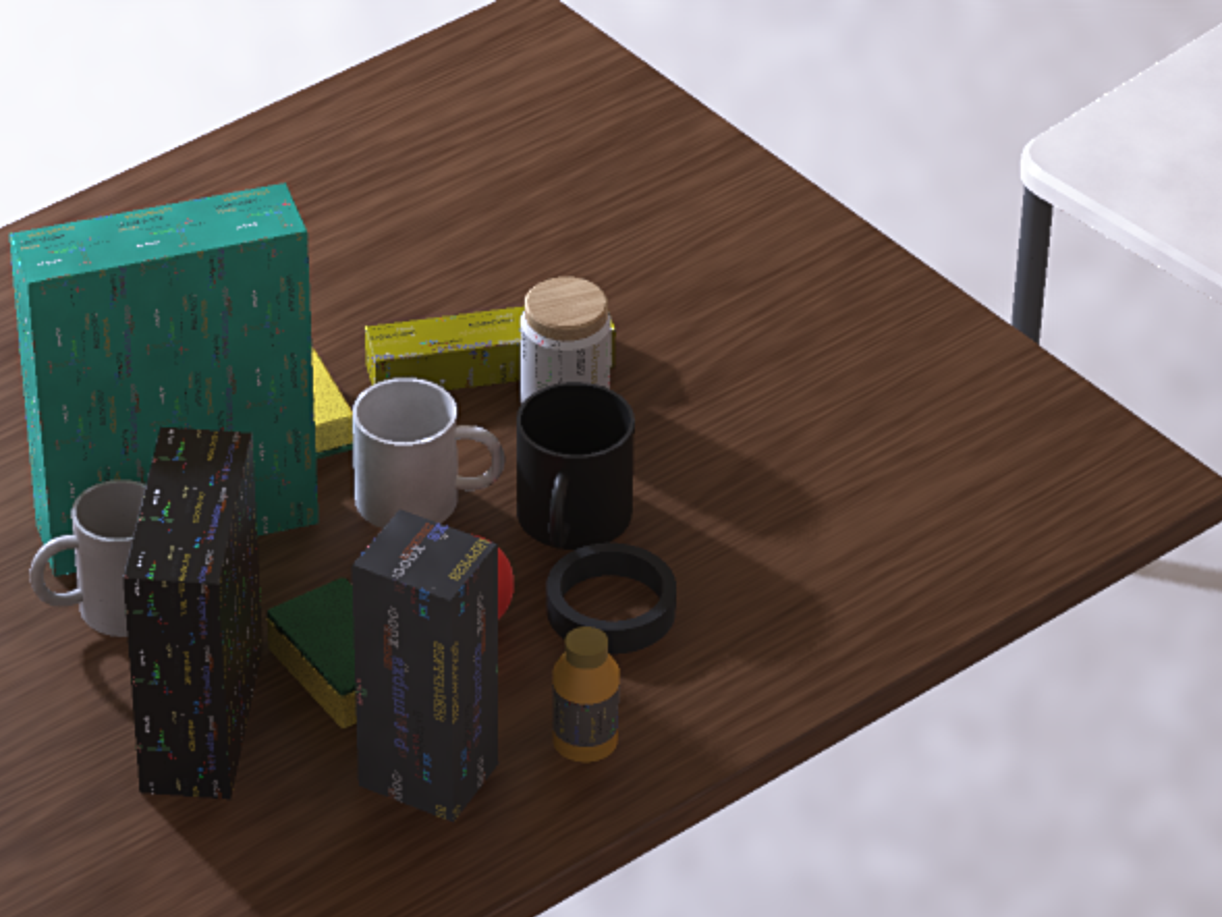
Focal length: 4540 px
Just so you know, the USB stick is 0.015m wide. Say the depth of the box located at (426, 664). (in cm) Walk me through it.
True span ≈ 9.8 cm
Endpoints: (355, 665), (496, 665)
Apparent span = 496 - 355 = 141 px
Distance from the camera = focal length × true span / apparent span = 4540 × 9.8 / 141 = 315.5 cm
